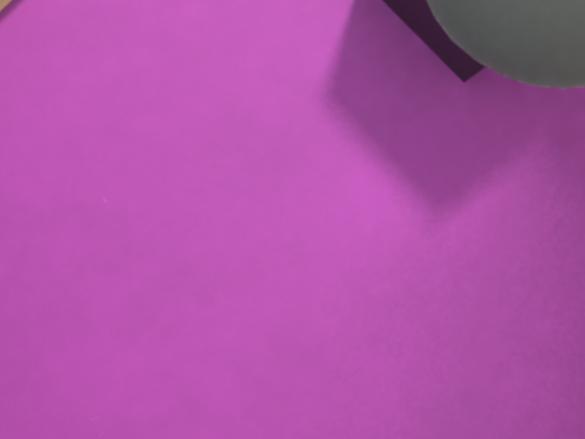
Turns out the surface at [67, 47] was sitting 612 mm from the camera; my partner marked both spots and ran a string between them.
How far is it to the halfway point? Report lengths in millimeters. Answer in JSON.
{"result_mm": 306}
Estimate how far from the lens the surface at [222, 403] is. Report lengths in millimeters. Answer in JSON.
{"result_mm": 536}
